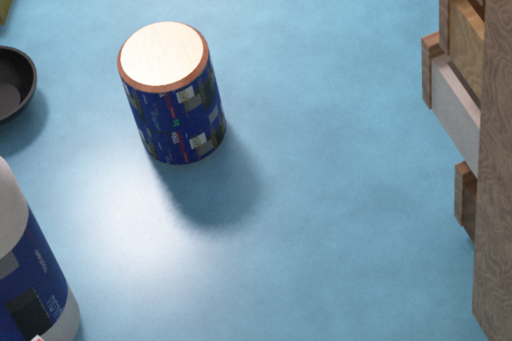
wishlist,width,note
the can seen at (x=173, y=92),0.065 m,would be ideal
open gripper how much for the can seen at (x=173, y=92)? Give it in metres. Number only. 0.071
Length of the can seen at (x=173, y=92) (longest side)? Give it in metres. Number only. 0.126
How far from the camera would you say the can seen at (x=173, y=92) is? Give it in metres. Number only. 0.921
